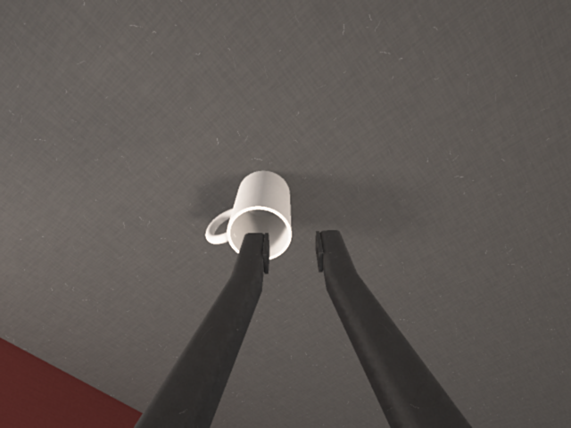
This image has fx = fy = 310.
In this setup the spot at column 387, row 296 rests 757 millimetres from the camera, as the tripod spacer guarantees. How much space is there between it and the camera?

757 millimetres

